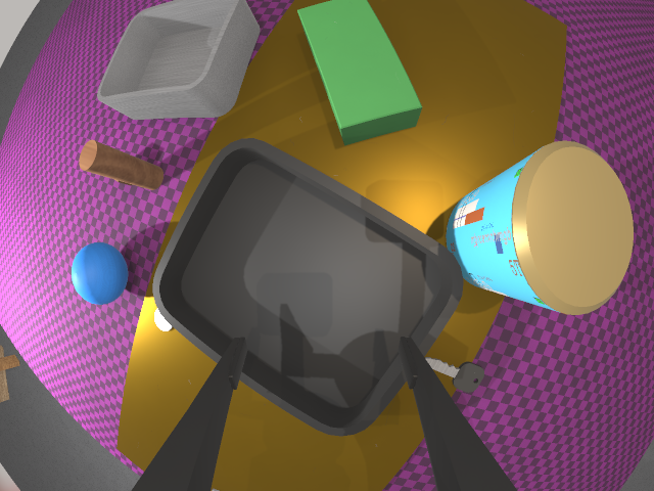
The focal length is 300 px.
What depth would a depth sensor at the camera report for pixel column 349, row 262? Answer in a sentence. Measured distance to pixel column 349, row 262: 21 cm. I'll go with the given 21 cm.
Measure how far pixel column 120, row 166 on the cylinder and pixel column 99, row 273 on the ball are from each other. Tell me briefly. Straight line: 9 cm.
